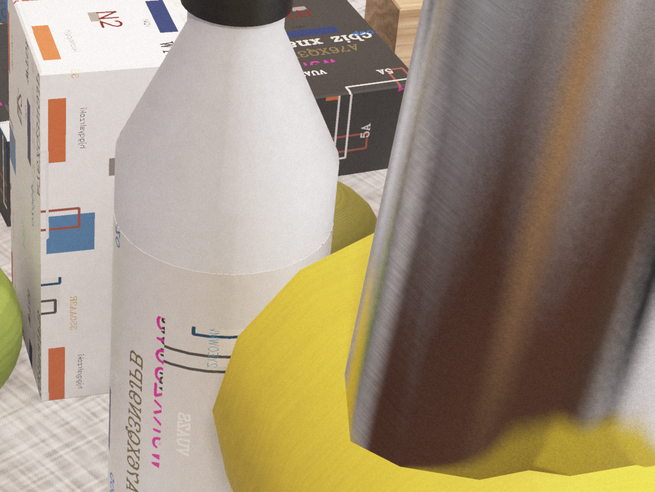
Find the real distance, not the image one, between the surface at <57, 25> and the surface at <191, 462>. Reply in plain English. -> It comes to 14.9 centimetres.
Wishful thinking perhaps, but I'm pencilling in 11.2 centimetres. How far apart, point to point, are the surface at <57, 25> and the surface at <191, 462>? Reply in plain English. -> About 14.9 centimetres, straight-line.
